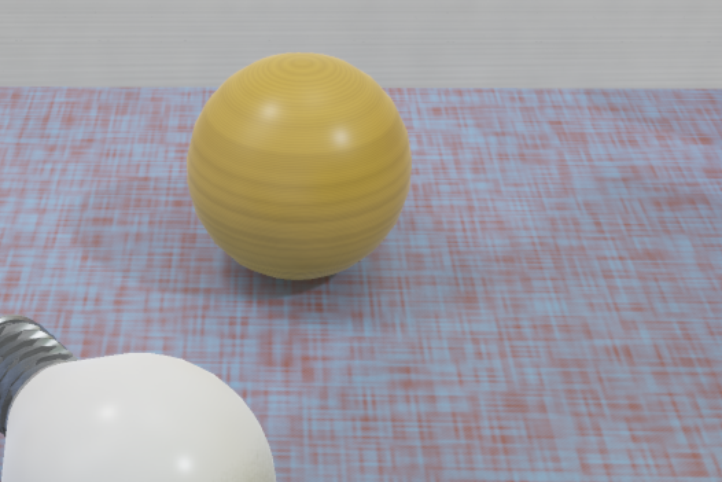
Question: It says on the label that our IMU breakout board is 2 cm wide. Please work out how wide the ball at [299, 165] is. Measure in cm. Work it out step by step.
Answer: Depth ~ 36.8 cm
Edge pixels: (187, 166), (411, 166)
Size in the image = 411 - 187 = 224 px
Focal length ~ 1280 px
Real size = depth * size in the image / focal length = 36.8 * 224 / 1280 = 6.4 cm
